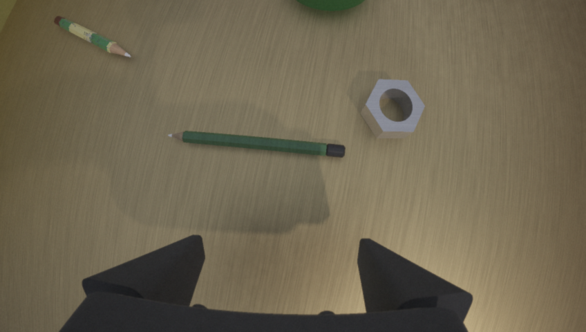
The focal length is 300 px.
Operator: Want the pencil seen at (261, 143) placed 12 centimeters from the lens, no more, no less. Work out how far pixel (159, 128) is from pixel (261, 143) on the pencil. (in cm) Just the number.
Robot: 7
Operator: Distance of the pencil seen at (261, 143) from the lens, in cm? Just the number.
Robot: 17
